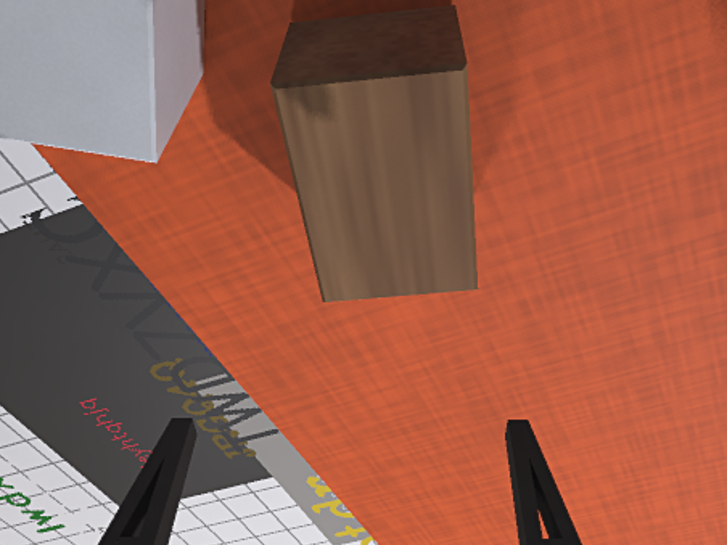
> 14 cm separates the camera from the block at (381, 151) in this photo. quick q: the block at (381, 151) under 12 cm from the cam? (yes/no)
no
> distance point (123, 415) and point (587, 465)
18 cm
